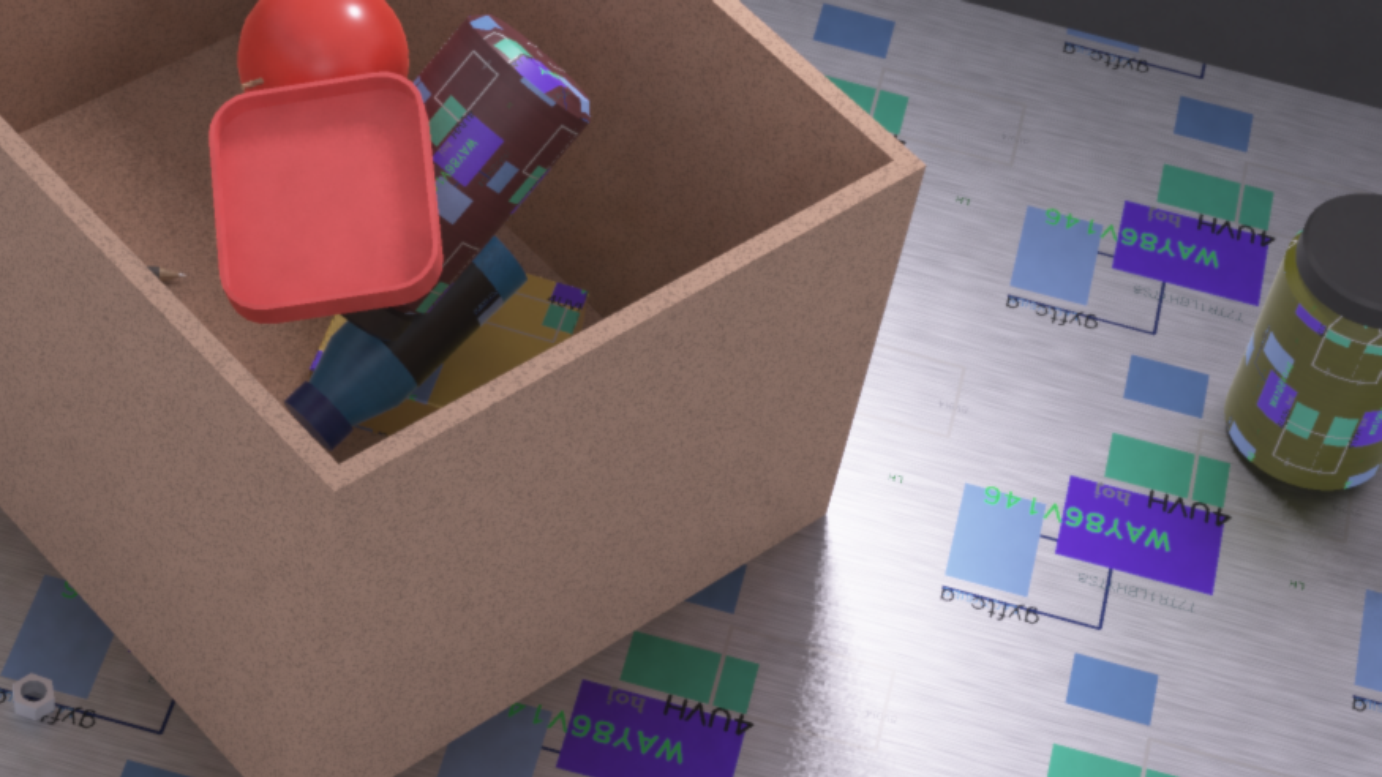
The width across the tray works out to 0.09 m.
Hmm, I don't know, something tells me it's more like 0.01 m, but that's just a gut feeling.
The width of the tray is 0.09 m.
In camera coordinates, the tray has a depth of 1.41 m.
